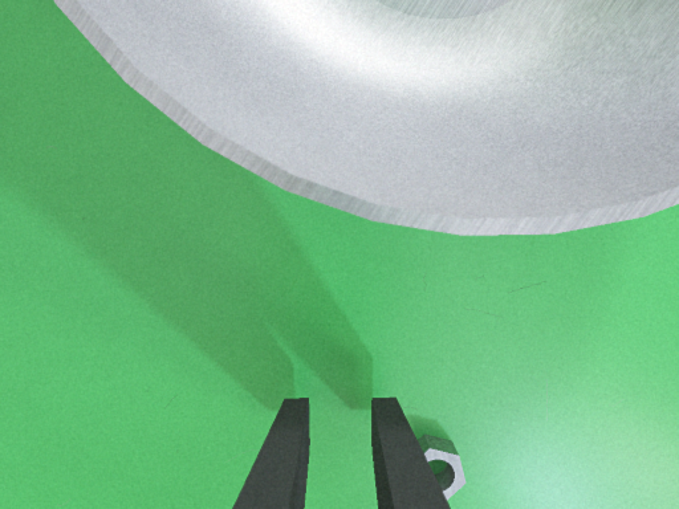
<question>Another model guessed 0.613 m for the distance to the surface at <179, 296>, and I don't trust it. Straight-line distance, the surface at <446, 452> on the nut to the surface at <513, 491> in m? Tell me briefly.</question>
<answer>It comes to 0.032 m.</answer>
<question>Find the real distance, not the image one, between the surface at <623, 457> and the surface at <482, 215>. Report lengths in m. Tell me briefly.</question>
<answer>They're about 0.117 m apart.</answer>
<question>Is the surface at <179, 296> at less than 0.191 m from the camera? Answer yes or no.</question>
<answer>Yes</answer>
